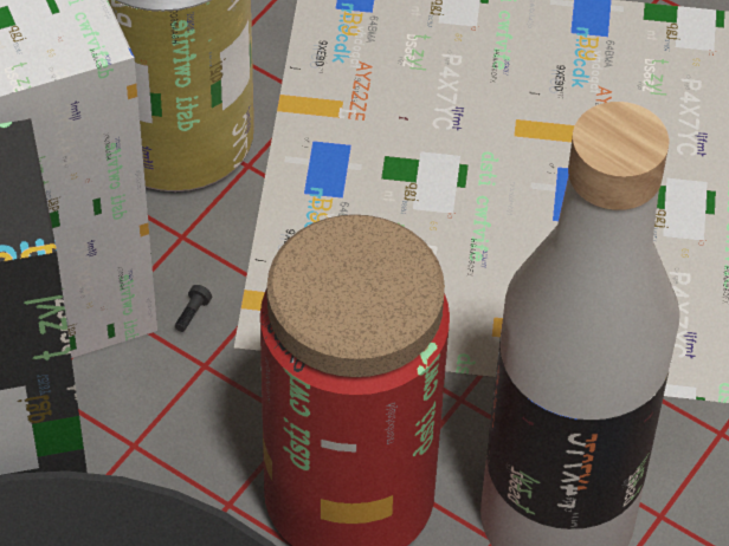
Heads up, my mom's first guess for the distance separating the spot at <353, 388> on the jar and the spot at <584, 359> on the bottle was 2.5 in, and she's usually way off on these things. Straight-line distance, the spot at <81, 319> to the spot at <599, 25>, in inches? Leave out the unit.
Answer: 11.2
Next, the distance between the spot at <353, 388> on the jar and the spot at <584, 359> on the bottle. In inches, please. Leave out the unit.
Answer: 3.1
